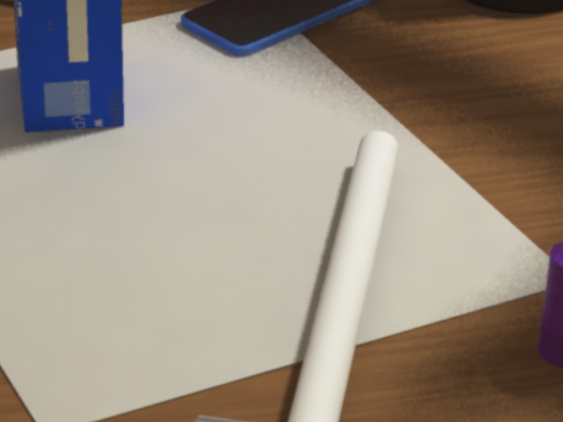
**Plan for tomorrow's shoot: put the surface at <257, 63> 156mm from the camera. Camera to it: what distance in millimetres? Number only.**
1317

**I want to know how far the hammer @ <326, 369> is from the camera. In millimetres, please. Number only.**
994

